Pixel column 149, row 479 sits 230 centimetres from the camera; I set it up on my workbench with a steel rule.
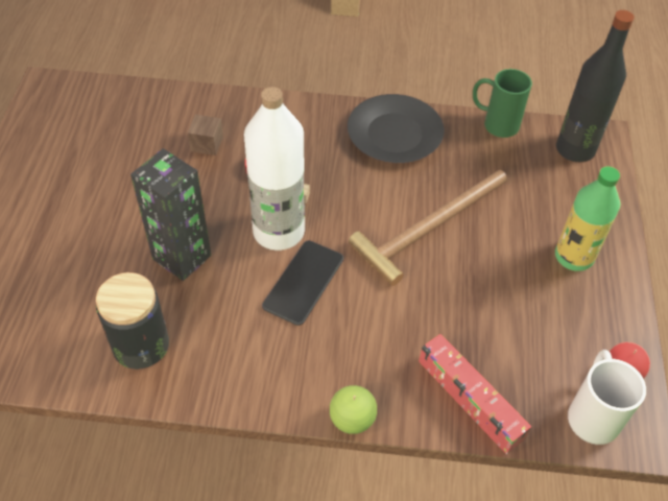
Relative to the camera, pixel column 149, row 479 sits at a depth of 230 centimetres.
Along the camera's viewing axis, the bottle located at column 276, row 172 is 141.6 centimetres out.
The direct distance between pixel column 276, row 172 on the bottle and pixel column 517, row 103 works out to 58.5 centimetres.
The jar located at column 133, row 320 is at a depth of 131.3 centimetres.
